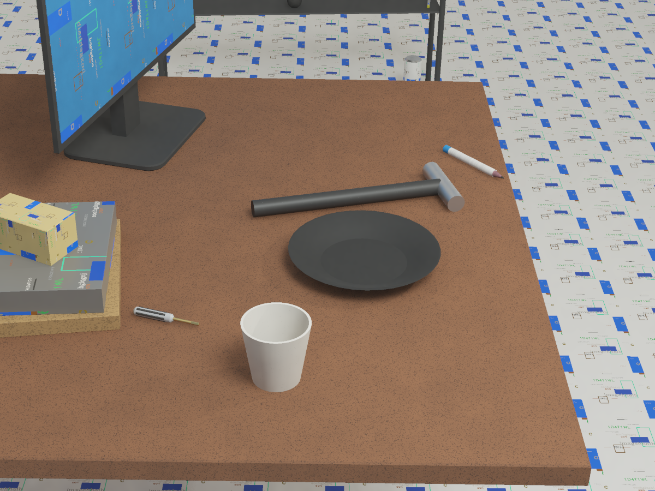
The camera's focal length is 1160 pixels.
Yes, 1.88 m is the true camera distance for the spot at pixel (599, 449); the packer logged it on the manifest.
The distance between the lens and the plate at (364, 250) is 1.33 m.
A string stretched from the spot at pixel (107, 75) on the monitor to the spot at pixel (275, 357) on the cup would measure 0.54 m.
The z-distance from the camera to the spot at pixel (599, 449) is 1.88 m.
